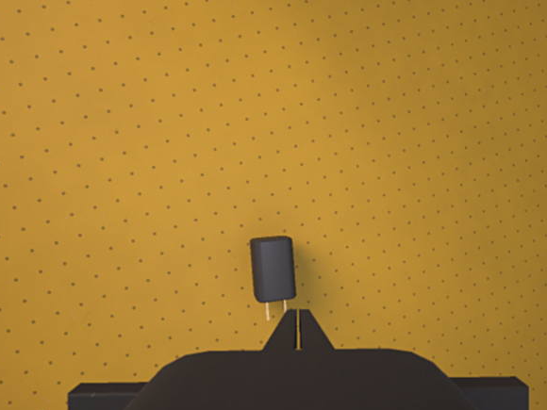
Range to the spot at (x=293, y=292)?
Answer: 23.8 cm
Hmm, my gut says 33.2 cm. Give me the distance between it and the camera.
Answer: 23.8 cm
